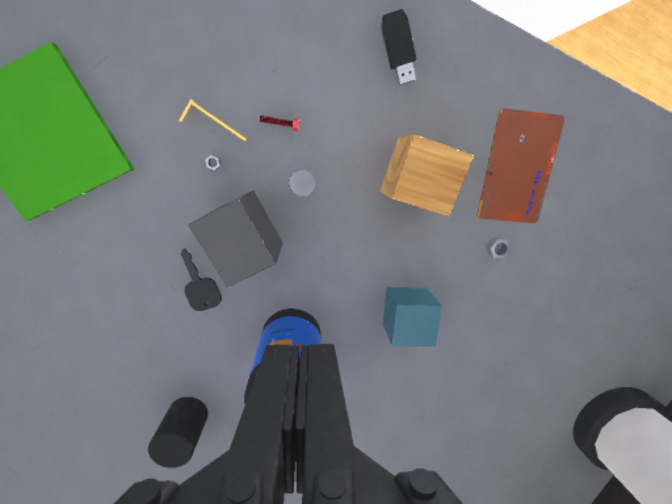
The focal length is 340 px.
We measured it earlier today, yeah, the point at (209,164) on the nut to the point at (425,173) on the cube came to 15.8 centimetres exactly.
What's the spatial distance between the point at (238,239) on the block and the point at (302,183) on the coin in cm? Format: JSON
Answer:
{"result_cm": 7.4}
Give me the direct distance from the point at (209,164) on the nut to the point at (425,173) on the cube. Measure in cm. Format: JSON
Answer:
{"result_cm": 15.8}
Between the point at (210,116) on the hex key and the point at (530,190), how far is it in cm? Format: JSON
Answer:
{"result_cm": 25.8}
